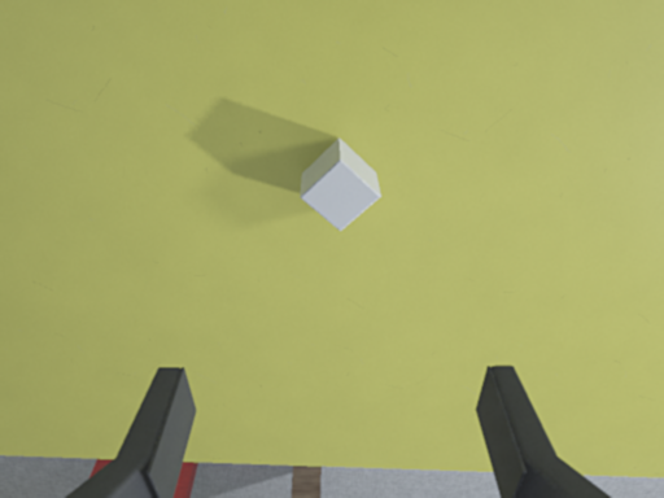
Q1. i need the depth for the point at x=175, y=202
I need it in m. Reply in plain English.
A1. The point at x=175, y=202 has a depth from the camera of 0.253m.

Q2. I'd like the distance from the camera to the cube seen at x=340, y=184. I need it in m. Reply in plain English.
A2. The depth of the cube seen at x=340, y=184 is 0.219m.

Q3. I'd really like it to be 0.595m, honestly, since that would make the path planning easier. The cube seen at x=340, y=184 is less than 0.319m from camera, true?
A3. Yes

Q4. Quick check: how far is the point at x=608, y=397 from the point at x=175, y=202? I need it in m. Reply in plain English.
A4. The 3D distance between the point at x=608, y=397 and the point at x=175, y=202 comes to 0.332m.

